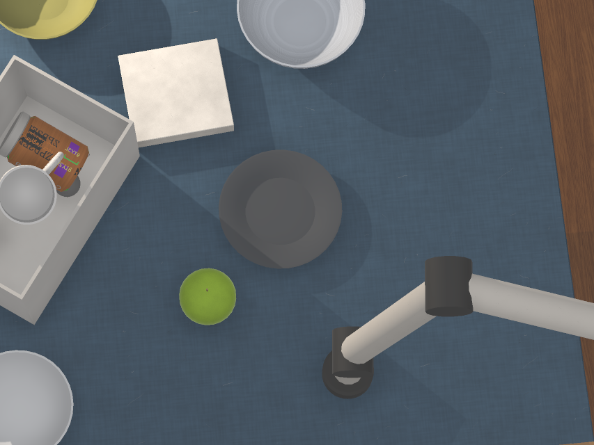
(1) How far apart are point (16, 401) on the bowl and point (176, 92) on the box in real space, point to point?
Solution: about 0.52 m
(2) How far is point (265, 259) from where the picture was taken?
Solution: about 3.02 m
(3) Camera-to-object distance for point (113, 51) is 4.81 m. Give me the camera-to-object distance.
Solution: 4.81 m
